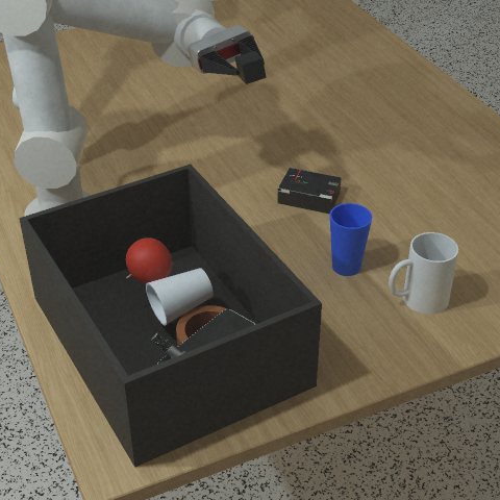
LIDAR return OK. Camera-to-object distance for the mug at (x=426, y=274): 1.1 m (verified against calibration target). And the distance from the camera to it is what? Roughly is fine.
1.1 m
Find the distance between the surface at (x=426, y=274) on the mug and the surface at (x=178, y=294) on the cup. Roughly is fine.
Approximately 0.3 m
